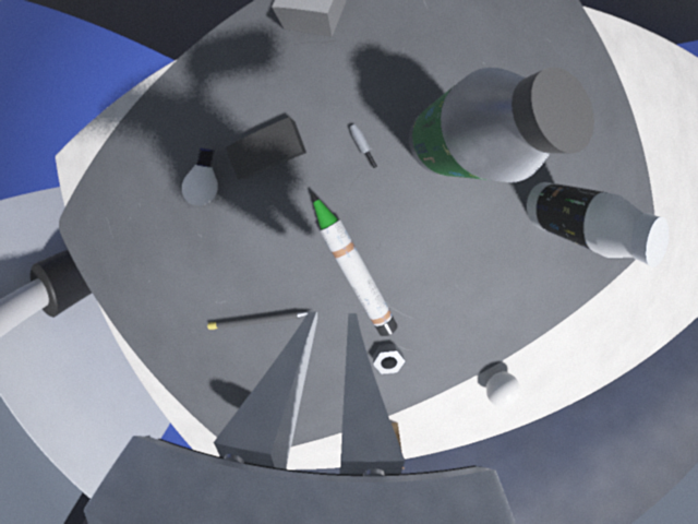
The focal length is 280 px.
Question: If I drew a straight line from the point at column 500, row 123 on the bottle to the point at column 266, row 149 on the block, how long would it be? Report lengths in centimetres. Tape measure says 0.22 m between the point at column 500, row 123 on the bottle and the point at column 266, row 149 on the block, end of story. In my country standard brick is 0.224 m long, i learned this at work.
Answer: Using the given value, 22 centimeters.

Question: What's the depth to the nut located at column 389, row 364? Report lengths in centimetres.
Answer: The camera is 36.3 centimeters from the nut located at column 389, row 364.

